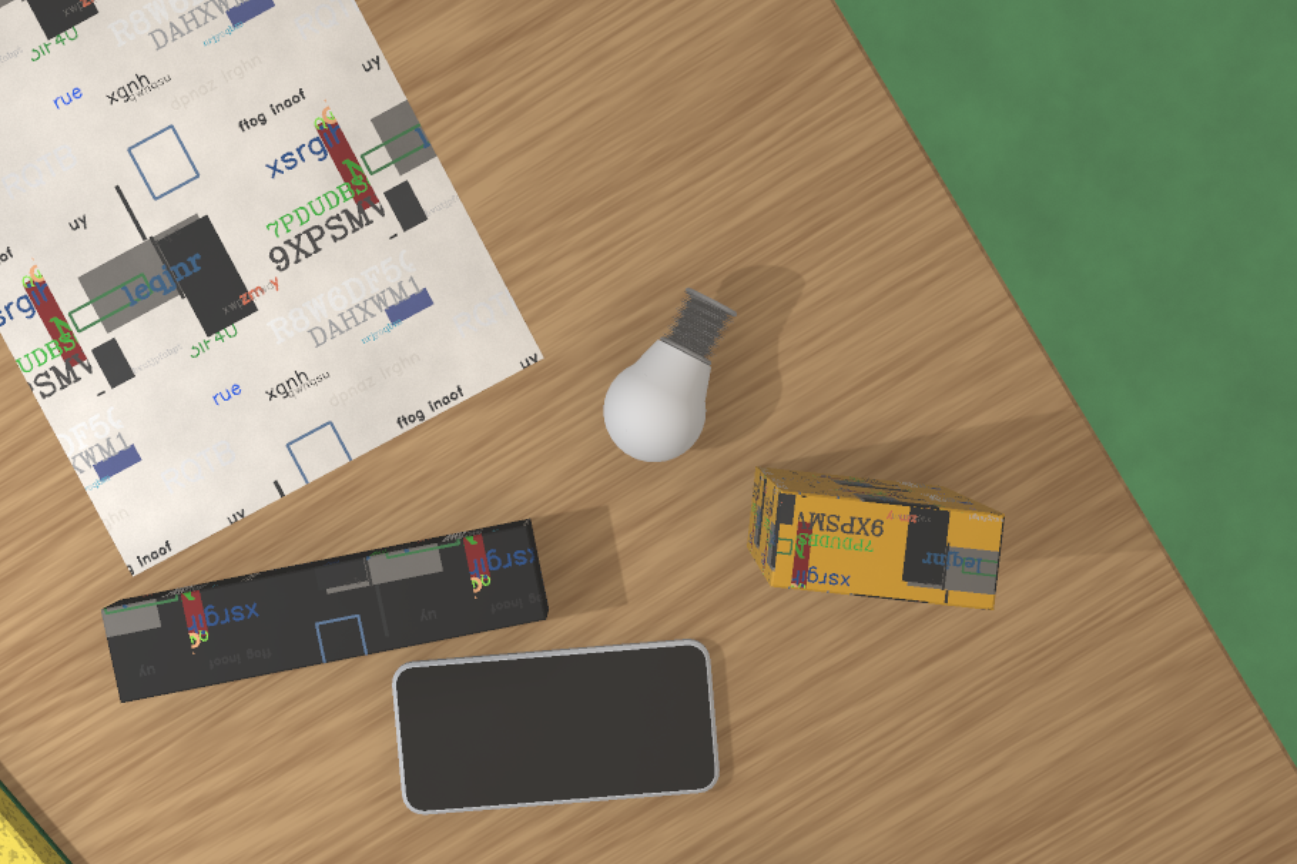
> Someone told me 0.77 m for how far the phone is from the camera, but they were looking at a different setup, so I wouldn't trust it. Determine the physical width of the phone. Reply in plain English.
Looks like 0.069 m.
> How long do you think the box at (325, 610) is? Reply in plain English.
0.19 m.
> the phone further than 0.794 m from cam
yes
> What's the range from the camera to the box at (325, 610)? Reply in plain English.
Estimated at 0.971 m.
